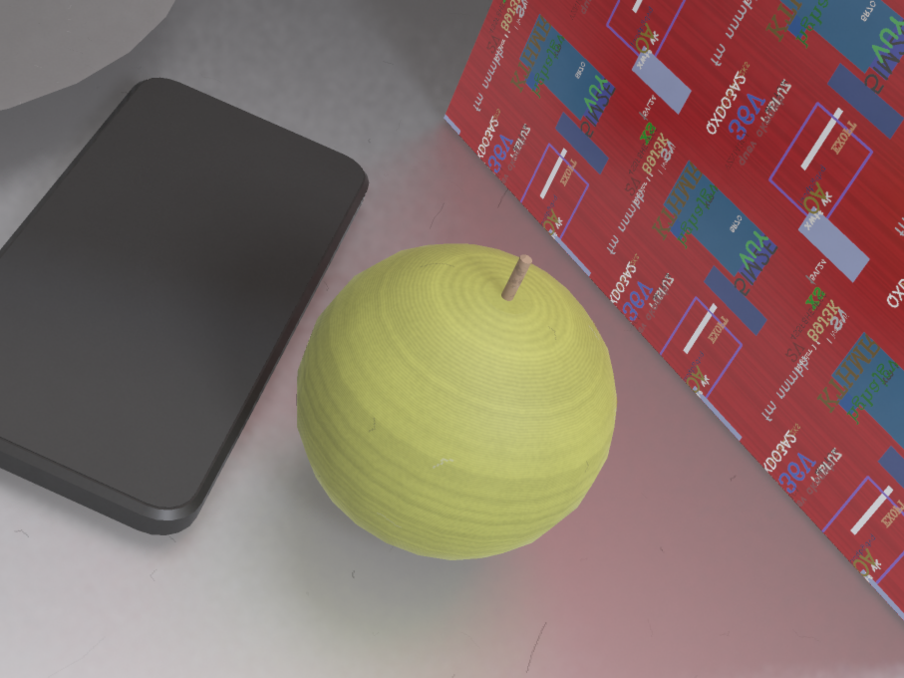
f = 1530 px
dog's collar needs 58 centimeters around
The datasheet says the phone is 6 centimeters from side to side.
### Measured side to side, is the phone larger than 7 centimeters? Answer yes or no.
no

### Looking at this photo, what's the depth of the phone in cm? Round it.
31 centimeters

